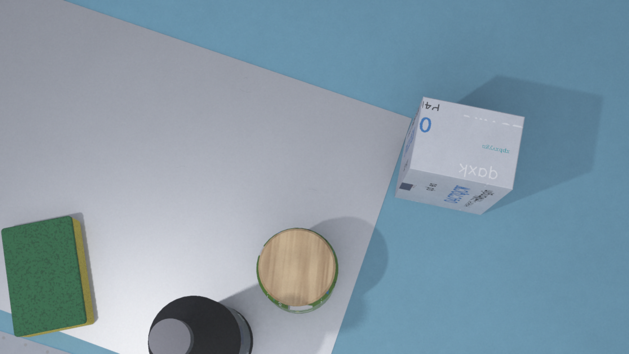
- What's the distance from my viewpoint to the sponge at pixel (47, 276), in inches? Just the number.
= 34.5
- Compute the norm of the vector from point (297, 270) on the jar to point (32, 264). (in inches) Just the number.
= 11.4
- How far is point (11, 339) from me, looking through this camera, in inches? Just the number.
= 62.4
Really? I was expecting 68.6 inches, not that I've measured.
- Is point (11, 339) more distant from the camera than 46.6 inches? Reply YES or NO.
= YES
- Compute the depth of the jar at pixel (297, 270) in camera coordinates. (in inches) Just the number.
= 31.3
